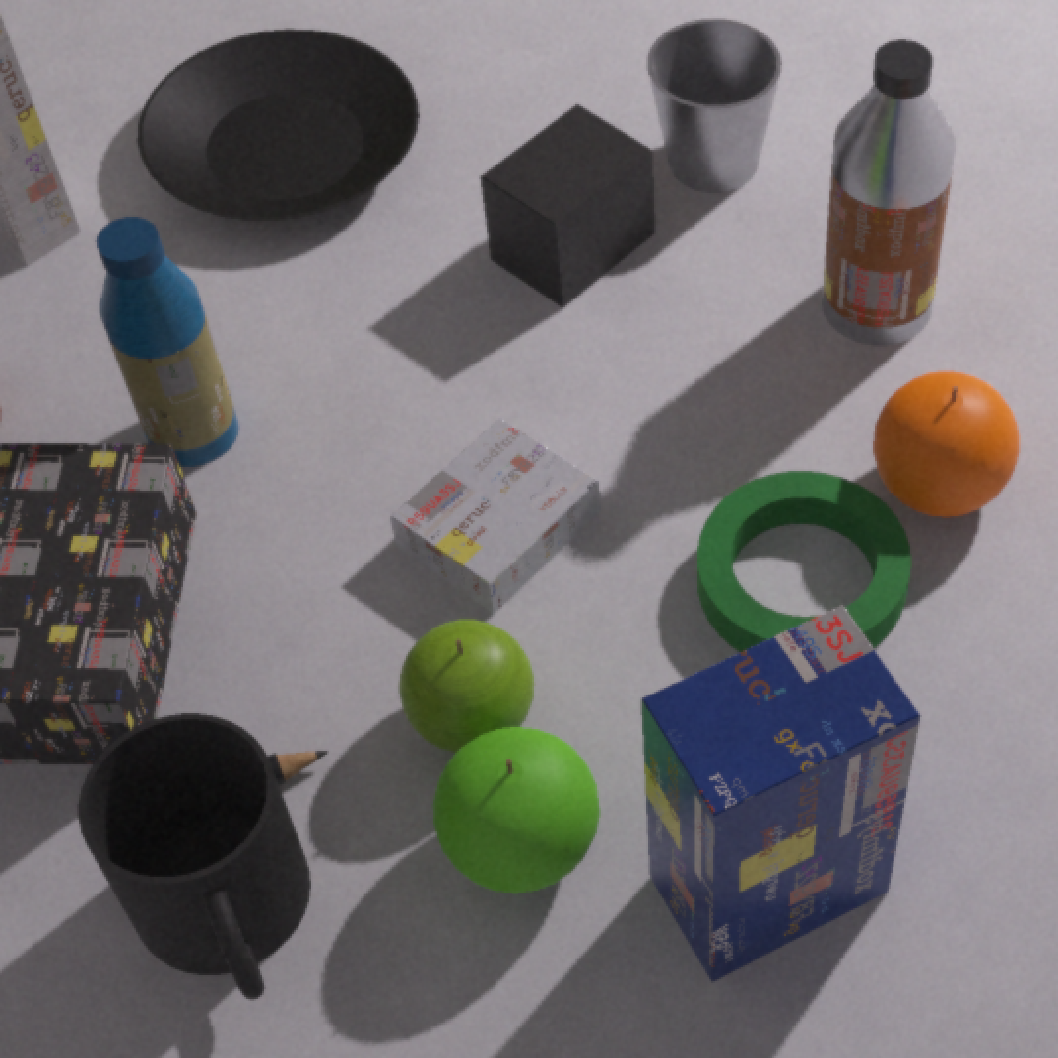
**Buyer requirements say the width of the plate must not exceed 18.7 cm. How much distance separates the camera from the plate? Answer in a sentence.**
The plate has a depth from the camera of 120.4 cm.

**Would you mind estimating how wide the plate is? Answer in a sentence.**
The width across the plate works out to 16.8 cm.

